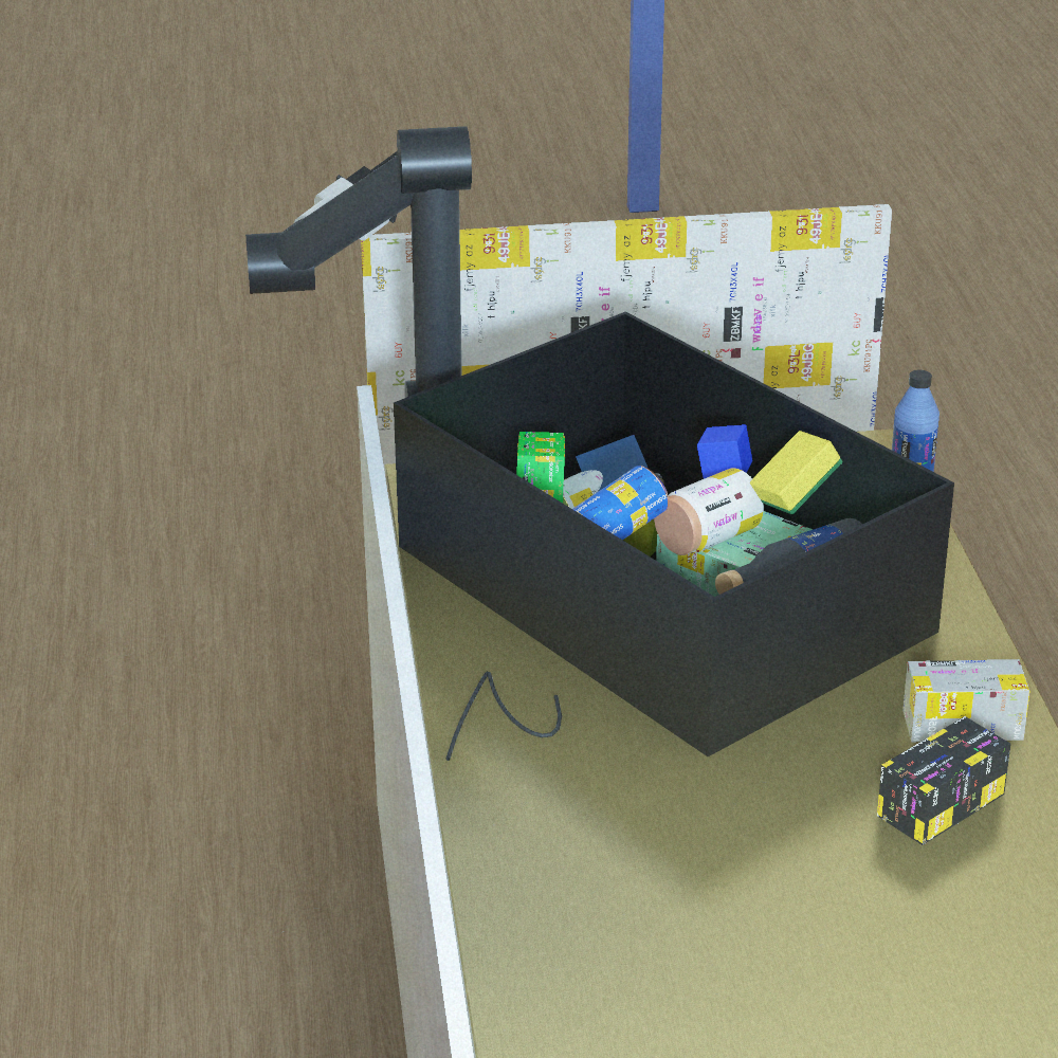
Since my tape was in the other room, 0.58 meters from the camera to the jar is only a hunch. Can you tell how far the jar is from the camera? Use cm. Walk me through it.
Physical size ≈ 13.3 cm
Opposite edges: (658, 534), (755, 492)
Size in the image = √((755 - 658)² + (534 - 492)²) = 106 px
Focal length ≈ 2390 px
Distance = focal length × physical size / size in the image = 2390 × 13.3 / 106 = 299.9 cm
